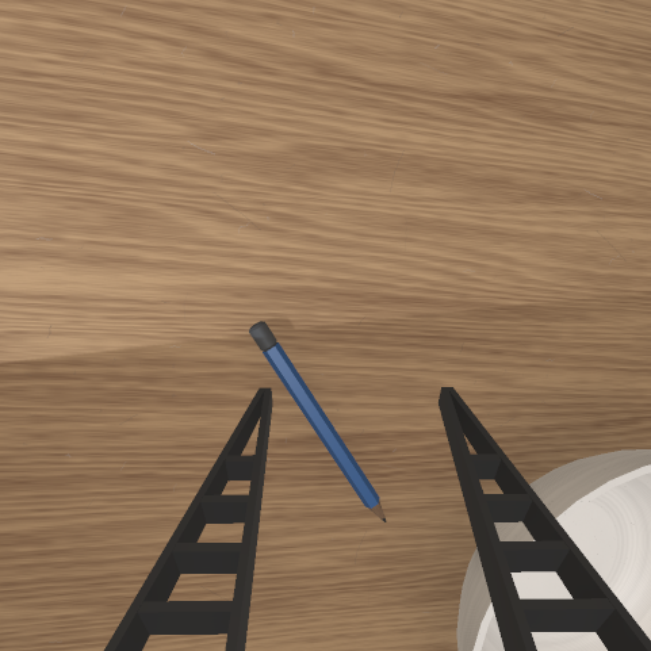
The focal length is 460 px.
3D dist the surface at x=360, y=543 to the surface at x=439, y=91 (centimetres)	19
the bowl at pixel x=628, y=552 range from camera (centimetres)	22.5
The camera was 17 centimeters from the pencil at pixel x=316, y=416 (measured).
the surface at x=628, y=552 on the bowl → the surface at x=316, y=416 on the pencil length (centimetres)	16.5
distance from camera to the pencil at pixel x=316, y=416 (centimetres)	17
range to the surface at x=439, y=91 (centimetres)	16.6
